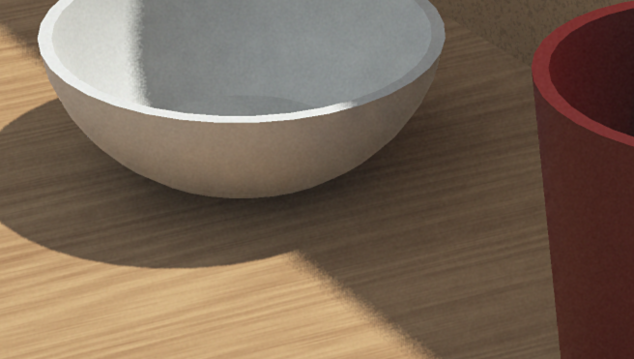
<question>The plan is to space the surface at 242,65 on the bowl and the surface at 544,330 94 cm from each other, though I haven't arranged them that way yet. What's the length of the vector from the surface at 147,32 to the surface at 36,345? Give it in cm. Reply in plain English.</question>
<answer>The straight-line distance between the surface at 147,32 and the surface at 36,345 is 11.3 cm.</answer>
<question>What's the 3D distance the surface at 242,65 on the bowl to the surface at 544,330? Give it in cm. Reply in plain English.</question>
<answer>Taking depth into account, the surface at 242,65 on the bowl and the surface at 544,330 are 12.4 cm apart.</answer>
